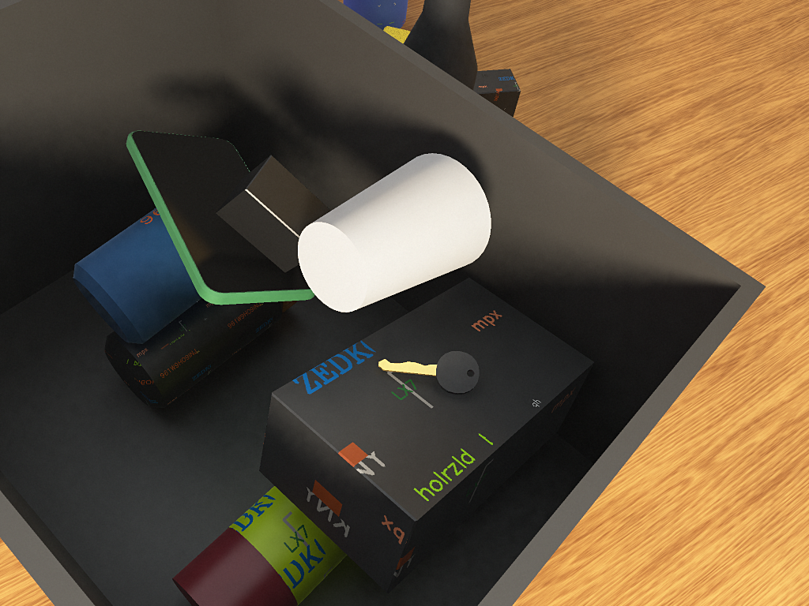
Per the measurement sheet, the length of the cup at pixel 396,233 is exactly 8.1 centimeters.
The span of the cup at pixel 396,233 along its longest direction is 8.1 centimeters.
